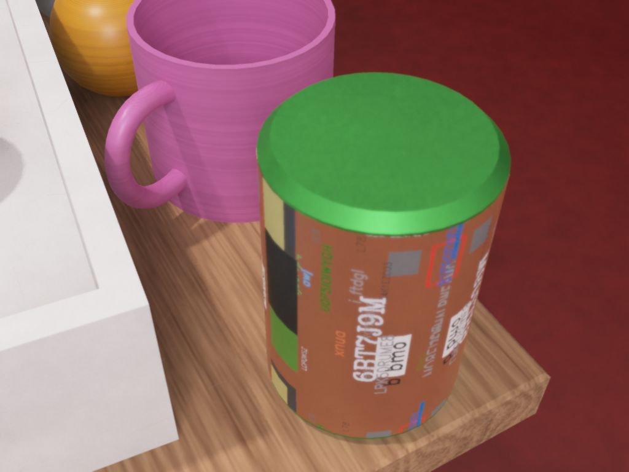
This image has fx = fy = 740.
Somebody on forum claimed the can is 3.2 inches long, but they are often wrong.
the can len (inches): 4.9
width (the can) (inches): 2.8
